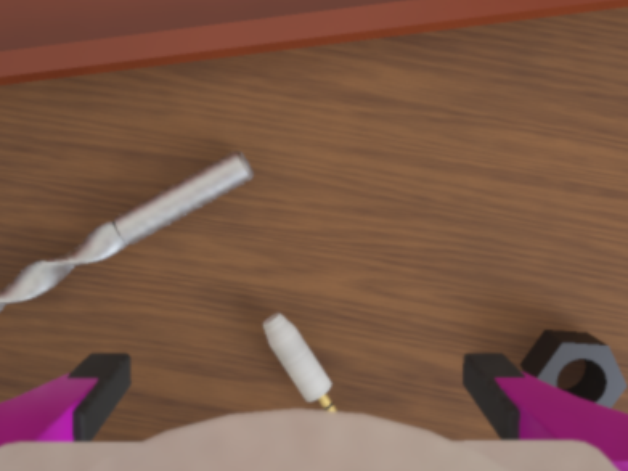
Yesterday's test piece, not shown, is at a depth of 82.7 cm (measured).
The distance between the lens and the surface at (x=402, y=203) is 18.4 cm.
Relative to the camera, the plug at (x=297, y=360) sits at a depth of 18.1 cm.
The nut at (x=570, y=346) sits 17.8 cm from the camera.
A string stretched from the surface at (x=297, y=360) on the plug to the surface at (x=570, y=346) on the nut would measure 8.8 cm.
